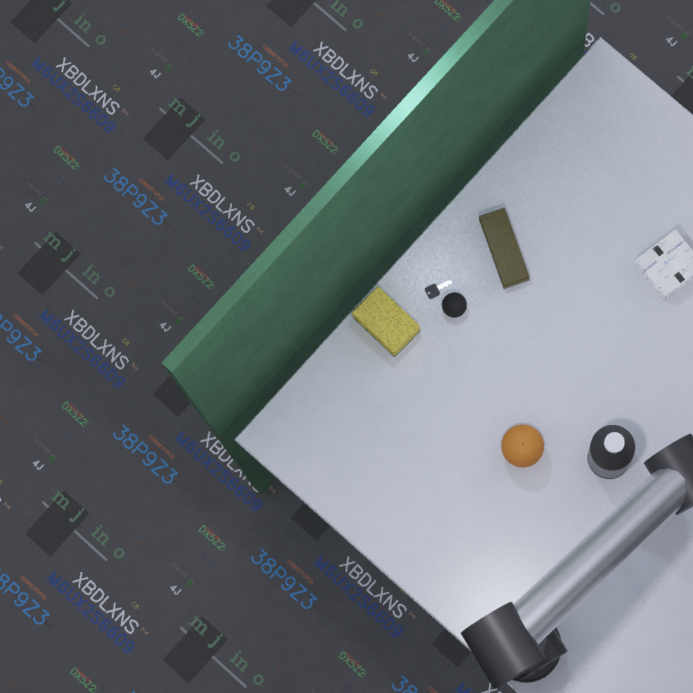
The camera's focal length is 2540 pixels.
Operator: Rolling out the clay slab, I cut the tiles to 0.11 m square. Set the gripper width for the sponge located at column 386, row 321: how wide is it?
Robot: Somewhere near 0.06 m.
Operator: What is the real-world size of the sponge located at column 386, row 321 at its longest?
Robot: Estimated 0.1 m.
